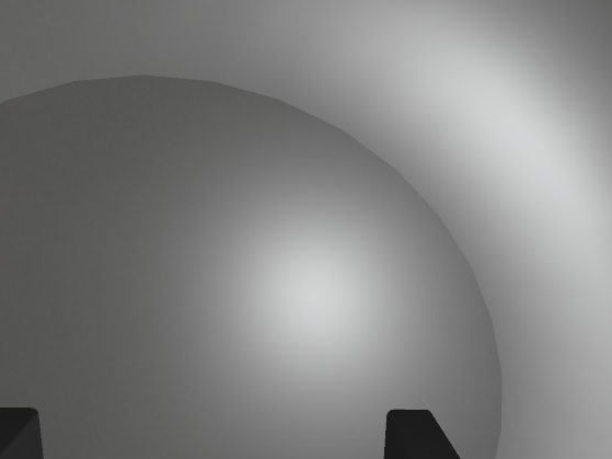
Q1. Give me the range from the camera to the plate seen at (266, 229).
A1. 0.078 m

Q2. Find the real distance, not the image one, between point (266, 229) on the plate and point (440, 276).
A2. 0.034 m

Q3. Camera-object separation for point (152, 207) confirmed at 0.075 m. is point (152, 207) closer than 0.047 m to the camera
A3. no

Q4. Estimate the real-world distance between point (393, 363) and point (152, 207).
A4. 0.055 m

